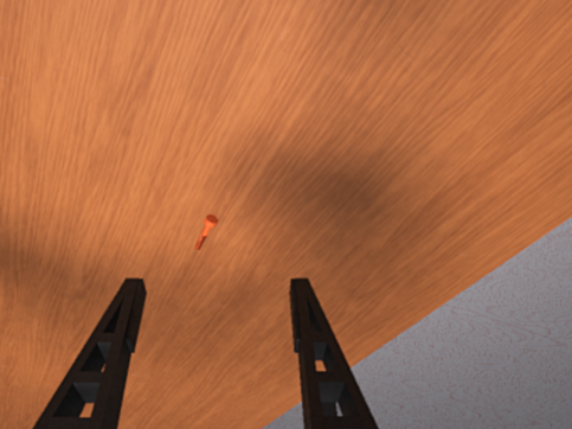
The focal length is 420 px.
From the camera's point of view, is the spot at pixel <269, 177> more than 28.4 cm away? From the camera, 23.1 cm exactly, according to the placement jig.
No.
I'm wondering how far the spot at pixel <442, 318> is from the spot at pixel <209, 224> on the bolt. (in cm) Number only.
160.6
